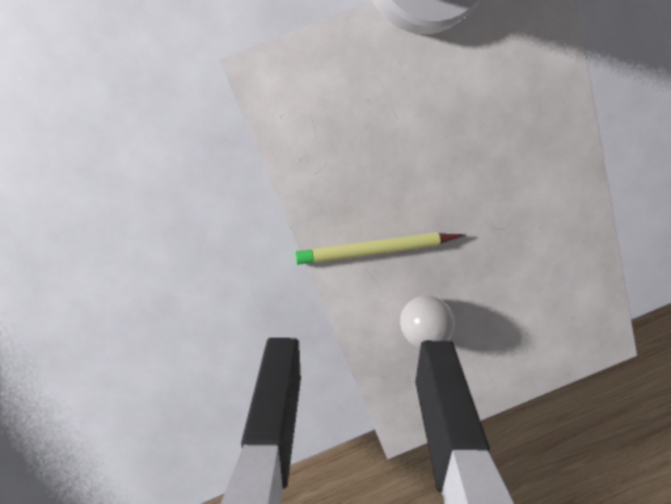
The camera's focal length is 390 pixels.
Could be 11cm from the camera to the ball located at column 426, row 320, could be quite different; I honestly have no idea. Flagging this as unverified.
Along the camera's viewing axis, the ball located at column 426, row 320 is 29.7cm out.
